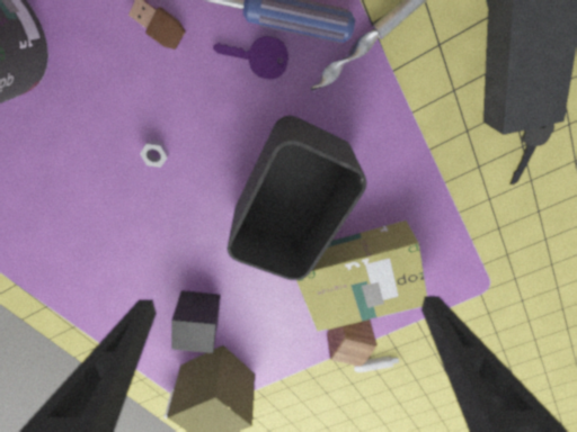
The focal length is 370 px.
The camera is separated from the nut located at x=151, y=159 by 10.4 in.
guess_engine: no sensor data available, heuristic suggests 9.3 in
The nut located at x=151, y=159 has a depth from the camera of 10.4 in.
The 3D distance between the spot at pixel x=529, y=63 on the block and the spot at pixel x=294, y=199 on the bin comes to 6.7 in.
